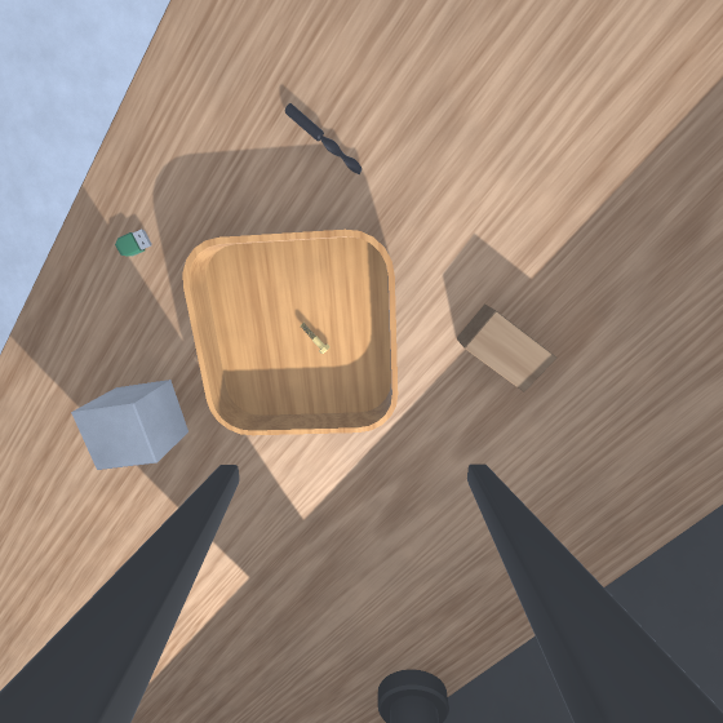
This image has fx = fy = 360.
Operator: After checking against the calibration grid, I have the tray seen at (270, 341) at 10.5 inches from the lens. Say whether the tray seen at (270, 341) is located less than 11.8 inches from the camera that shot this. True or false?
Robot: True.
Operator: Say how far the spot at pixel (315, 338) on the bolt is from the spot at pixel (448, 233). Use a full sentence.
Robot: A straight line from the spot at pixel (315, 338) on the bolt to the spot at pixel (448, 233) would be 4.6 inches long.
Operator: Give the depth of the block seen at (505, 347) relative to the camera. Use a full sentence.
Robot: The block seen at (505, 347) is at a depth of 9.2 inches.
